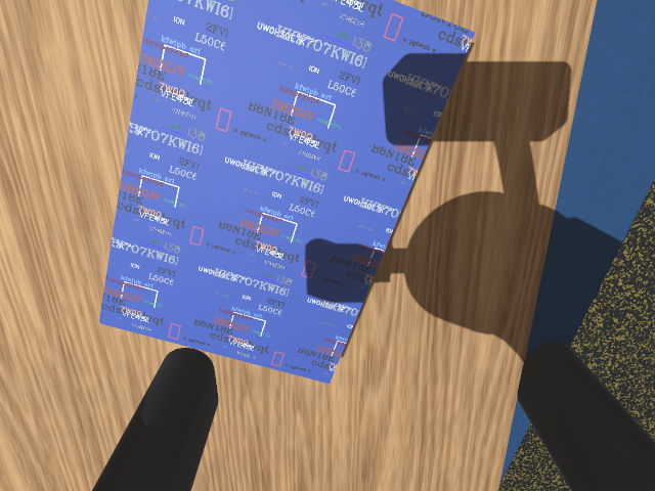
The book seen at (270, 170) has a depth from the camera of 173 mm.
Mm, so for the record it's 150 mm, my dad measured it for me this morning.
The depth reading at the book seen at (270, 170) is 150 mm.
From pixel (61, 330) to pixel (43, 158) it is 84 mm.
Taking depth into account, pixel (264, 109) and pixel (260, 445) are 179 mm apart.
